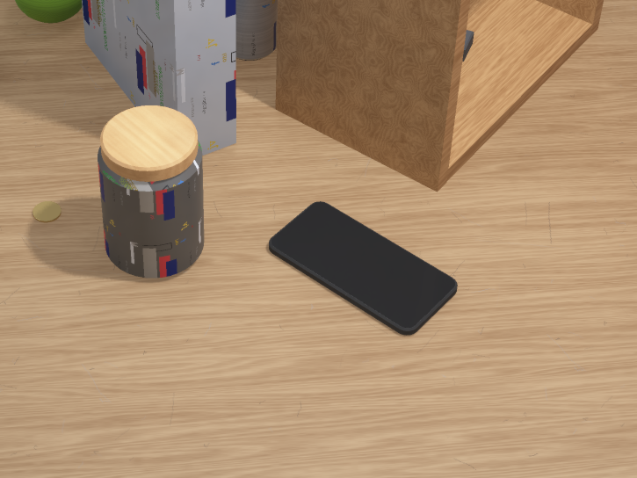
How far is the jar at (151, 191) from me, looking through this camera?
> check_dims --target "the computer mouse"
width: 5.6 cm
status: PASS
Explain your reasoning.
Actual span ≈ 7.8 cm
Endpoints: (100, 193), (202, 190)
Apparent span = √((202 − 100)² + (193 − 190)²) = 102 px
Focal length ≈ 1510 px
Depth = focal length × actual span ÷ apparent span = 1510 × 7.8 ÷ 102 = 115.5 cm
